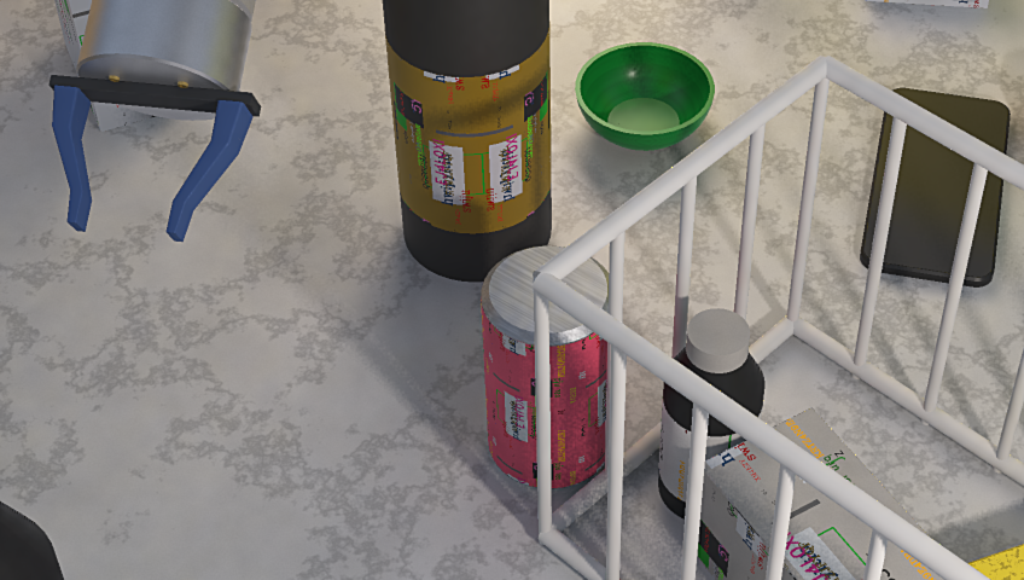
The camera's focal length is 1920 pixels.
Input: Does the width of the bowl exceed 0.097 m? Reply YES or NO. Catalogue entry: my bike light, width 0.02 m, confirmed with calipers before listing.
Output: NO
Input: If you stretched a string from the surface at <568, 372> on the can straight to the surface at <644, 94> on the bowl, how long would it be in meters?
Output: Around 0.323 m
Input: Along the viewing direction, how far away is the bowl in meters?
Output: Around 1.206 m
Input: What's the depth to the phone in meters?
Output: Around 1.136 m
